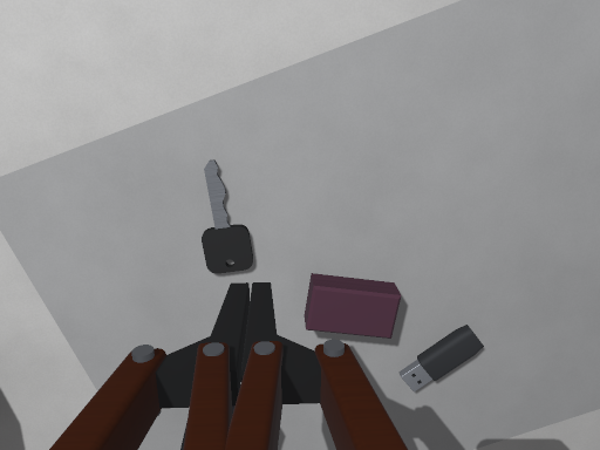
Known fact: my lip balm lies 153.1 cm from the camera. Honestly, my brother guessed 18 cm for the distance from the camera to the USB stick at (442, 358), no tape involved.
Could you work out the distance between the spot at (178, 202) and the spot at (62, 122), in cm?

The segment joining the spot at (178, 202) and the spot at (62, 122) has a length of 5.7 cm.

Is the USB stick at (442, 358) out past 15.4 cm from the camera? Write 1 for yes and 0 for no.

1

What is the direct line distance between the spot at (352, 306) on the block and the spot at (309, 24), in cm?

A string stretched from the spot at (352, 306) on the block to the spot at (309, 24) would measure 12.2 cm.

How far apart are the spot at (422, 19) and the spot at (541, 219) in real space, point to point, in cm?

From the spot at (422, 19) to the spot at (541, 219) it is 10.8 cm.

